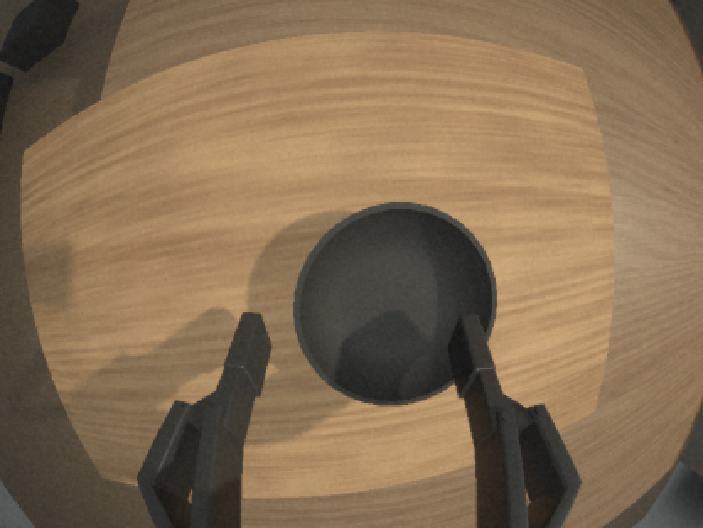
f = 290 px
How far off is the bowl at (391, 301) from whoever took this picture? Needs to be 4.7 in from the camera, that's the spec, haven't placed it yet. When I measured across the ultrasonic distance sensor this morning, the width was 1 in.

5.9 in

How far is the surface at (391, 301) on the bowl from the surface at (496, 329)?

2.8 in

